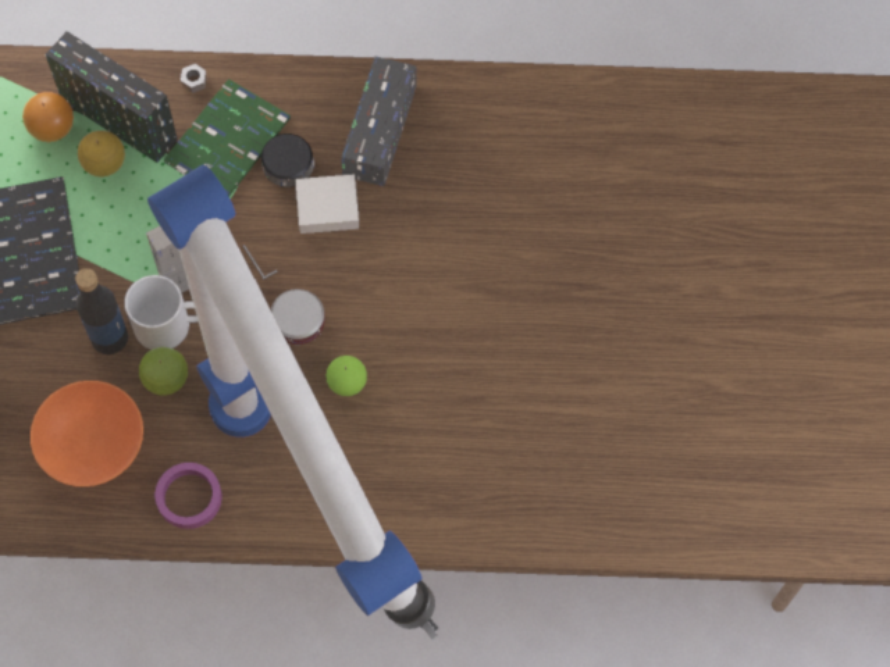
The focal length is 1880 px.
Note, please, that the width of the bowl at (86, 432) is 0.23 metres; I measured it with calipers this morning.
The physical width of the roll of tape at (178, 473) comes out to 0.13 metres.
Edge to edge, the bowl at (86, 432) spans 0.23 metres.
